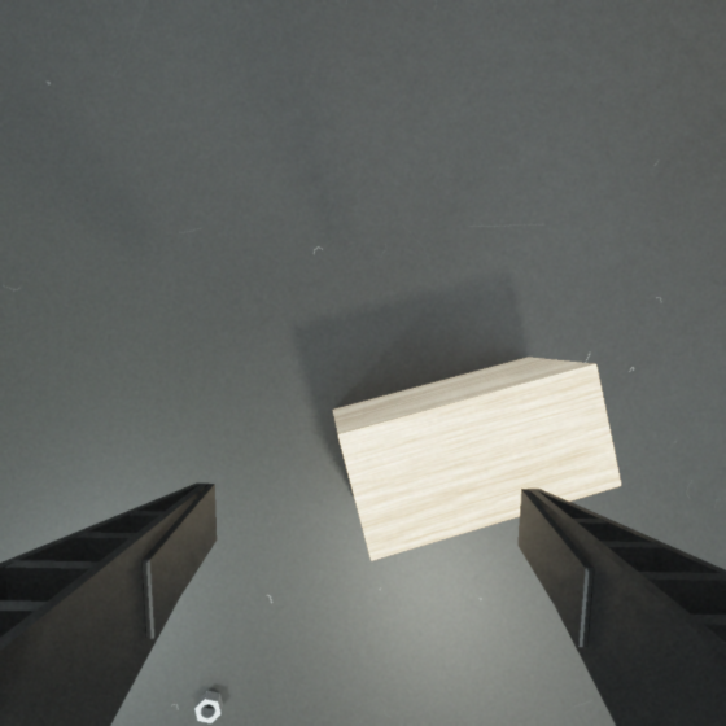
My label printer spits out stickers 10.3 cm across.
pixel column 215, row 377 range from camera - 25.1 cm
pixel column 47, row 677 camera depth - 6.3 cm
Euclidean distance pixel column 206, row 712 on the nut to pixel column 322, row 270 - 26.4 cm
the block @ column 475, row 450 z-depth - 20.1 cm
